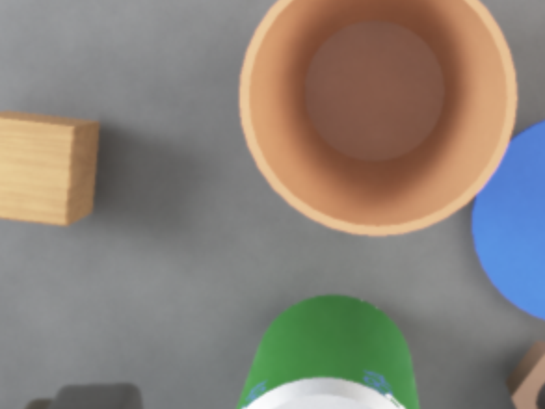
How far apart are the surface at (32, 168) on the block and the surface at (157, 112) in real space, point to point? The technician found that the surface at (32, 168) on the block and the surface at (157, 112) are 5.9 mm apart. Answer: I think there's been a mix-up: it looks like 5.9 cm, not 5.9 mm.
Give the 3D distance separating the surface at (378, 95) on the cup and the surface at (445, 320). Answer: 9.9 cm
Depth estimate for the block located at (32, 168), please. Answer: 39.3 cm
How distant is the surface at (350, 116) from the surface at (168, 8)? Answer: 8.6 cm
